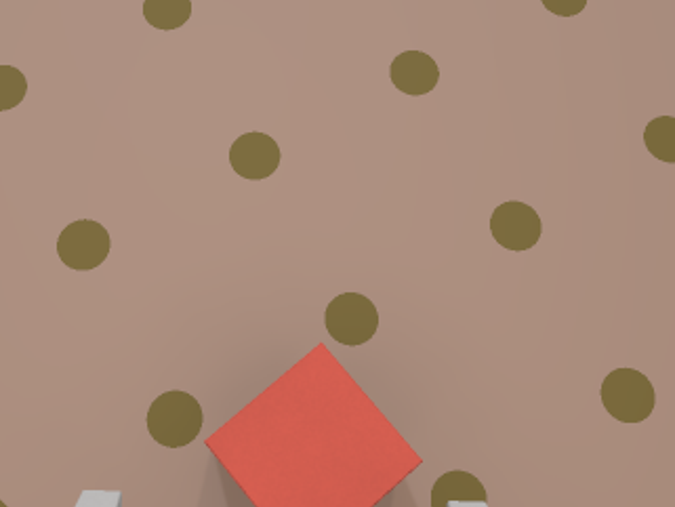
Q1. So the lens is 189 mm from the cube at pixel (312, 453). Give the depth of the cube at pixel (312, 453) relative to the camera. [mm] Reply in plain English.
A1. 189 mm.

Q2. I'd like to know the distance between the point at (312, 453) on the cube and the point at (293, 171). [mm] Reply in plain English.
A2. 89 mm

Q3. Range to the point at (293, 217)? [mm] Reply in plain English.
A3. 240 mm.

